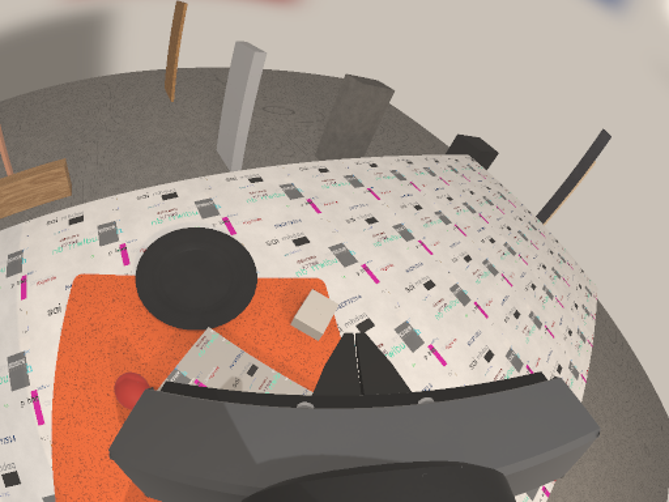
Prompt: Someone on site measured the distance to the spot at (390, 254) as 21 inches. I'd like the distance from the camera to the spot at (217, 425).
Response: 2.3 inches

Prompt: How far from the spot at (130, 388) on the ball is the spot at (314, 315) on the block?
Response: 9.2 inches

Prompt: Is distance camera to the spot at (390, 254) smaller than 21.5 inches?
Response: yes

